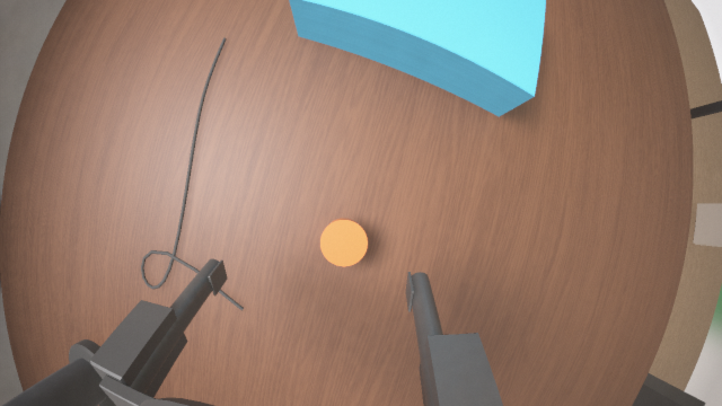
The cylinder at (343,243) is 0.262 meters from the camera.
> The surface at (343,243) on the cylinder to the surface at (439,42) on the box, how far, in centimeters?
20.4
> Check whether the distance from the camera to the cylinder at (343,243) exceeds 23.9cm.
yes
